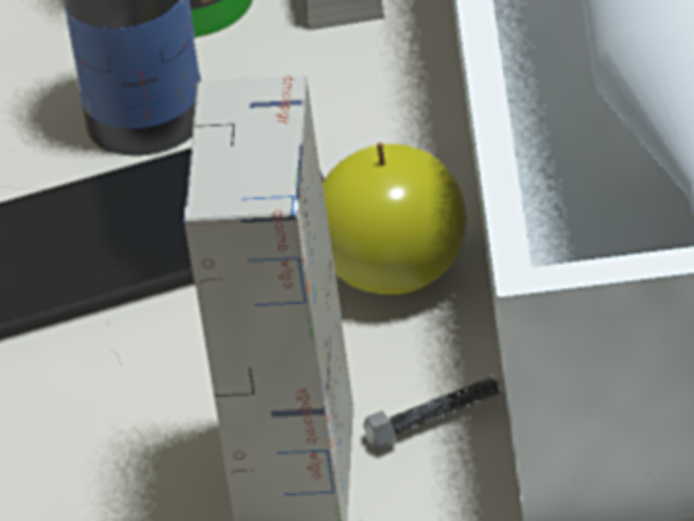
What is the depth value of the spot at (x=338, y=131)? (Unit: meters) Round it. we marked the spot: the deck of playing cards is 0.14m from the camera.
approximately 2.2m
